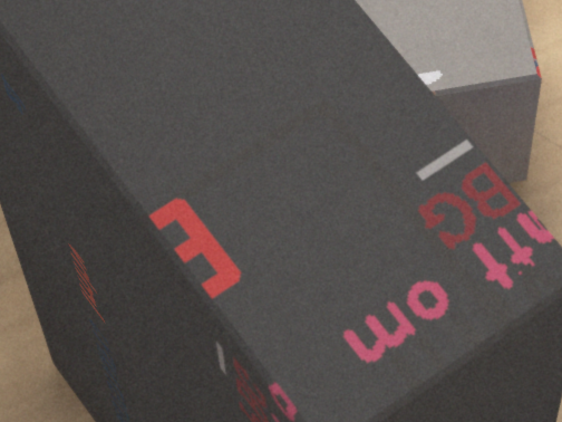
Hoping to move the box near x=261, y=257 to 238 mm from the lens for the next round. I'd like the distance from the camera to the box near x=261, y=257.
280 mm
